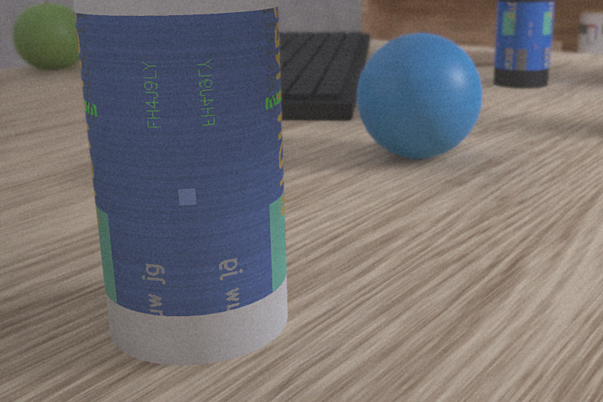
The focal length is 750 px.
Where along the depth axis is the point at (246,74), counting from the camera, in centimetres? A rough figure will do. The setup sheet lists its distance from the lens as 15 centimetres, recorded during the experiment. 15 centimetres
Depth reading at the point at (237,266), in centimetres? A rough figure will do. 16 centimetres
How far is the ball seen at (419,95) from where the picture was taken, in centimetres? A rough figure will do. 29 centimetres
